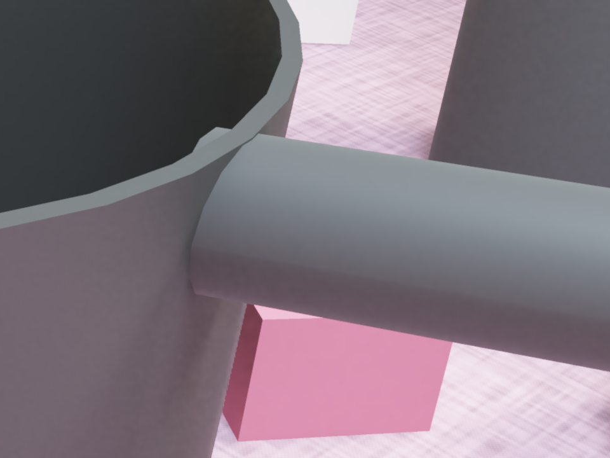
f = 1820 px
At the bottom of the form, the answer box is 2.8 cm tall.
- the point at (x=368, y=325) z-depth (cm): 22.4
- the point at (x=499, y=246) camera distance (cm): 21.1
